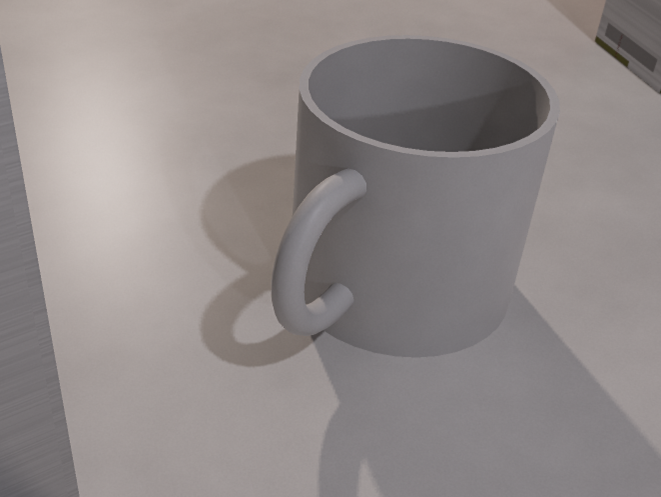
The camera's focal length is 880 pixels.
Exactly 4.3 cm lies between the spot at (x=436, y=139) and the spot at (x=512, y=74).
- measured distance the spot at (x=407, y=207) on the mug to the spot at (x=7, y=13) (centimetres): 35
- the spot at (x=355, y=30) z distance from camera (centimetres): 52.4
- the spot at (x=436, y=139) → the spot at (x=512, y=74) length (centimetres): 4.3
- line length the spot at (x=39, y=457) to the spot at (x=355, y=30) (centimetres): 36.5
